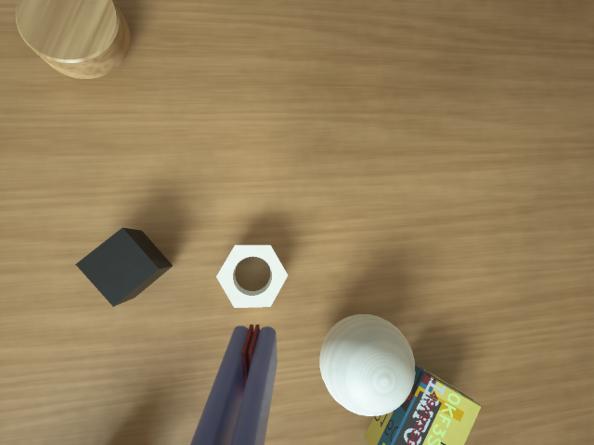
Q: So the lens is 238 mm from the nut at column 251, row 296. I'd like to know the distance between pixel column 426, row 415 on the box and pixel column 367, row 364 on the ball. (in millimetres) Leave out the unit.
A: 81
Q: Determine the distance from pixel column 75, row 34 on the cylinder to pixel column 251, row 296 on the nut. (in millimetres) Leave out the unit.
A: 237
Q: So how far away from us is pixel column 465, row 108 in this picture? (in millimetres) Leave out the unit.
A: 303
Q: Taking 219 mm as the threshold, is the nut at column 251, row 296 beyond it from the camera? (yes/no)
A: yes
